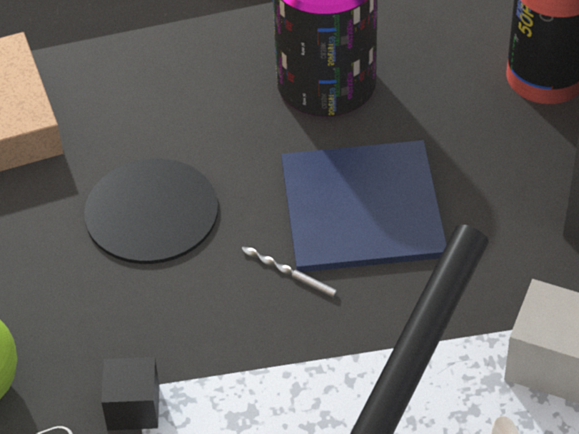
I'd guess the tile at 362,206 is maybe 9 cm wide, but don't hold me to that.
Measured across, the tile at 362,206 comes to 10.2 cm.
